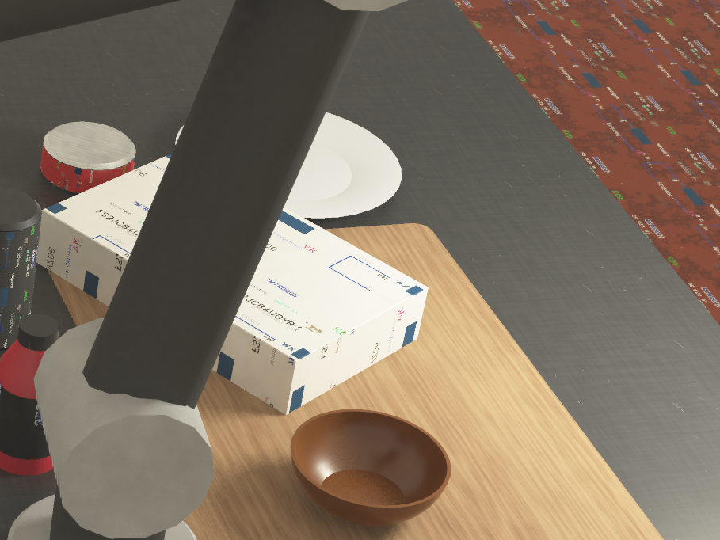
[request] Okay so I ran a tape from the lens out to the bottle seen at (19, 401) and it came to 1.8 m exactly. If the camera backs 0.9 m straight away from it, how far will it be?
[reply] 2.7 m.
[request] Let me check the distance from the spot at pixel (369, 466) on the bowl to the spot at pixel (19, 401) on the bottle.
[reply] About 0.29 m.
